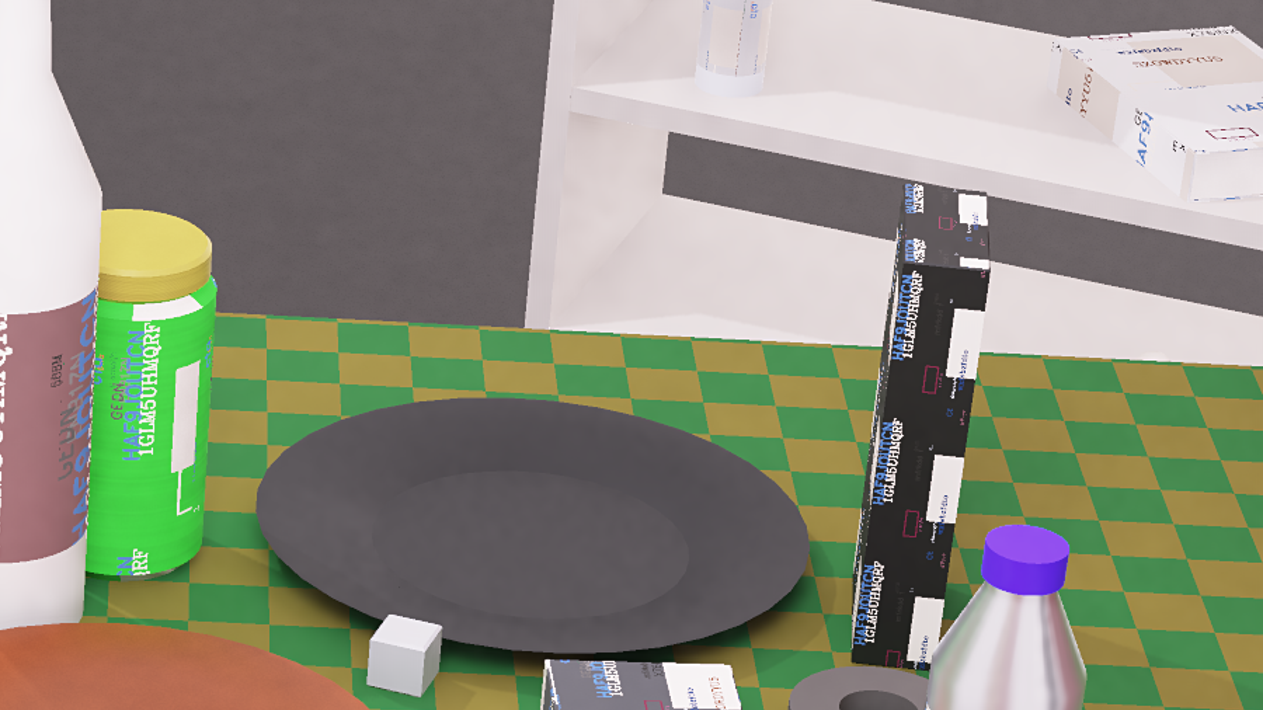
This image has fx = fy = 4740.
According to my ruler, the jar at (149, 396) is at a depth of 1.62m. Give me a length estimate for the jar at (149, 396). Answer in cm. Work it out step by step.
Distance from the camera = 162.0 cm (given)
Edges: (144, 579), (160, 214)
Span in pixels = sqrt((160 - 144)^2 + (579 - 214)^2) = 365 px
Real span = distance from the camera * span in pixels / focal length = 162.0 * 365 / 4740 = 12.5 cm
